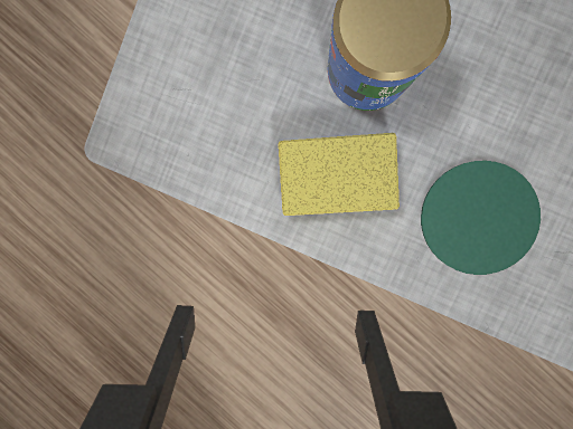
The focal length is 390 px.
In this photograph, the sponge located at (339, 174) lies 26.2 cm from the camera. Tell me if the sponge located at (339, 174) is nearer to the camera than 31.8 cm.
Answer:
yes
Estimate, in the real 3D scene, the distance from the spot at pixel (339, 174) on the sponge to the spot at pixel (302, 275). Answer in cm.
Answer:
~8.2 cm
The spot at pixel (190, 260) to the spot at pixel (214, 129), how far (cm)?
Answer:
~10.2 cm
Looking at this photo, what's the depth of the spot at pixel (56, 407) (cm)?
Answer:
~31.5 cm
